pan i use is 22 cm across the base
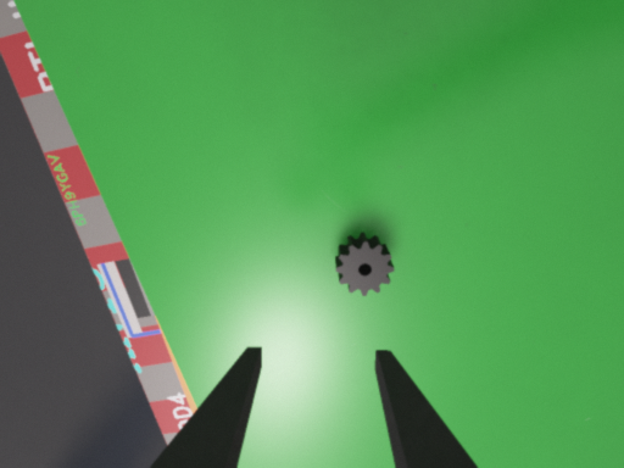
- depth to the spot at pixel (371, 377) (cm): 22
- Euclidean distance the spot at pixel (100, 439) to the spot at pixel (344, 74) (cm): 134
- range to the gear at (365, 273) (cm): 19
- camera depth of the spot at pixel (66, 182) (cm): 19
